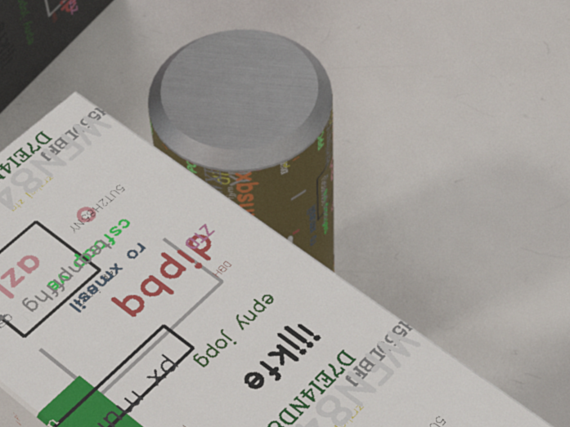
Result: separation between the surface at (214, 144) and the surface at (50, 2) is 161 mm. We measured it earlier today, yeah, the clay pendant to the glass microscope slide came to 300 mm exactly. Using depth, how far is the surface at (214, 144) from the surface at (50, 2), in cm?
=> 16.1
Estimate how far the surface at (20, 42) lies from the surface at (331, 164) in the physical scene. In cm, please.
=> 15.1
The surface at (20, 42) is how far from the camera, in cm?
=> 49.7
